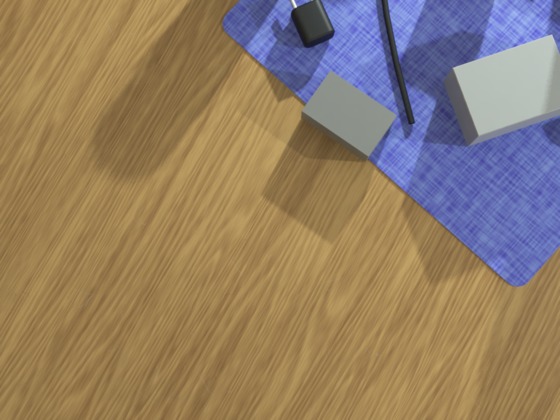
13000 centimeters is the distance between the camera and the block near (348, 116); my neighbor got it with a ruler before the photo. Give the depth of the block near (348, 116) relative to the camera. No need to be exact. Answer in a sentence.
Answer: About 89 centimeters, going by the photo. Is 13000 centimeters a typo?
